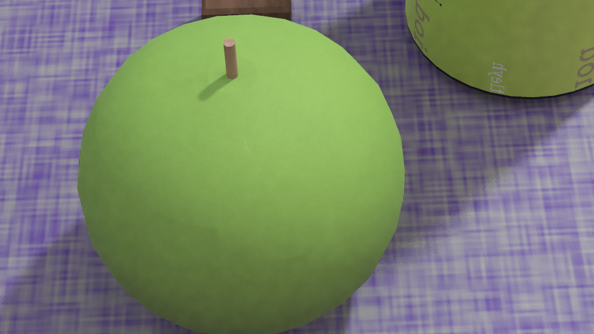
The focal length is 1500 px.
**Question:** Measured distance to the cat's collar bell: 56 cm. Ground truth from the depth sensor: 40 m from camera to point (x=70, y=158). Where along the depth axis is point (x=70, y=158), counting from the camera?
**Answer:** It looks closer to 40 cm, so I'd double-check that 40 m.

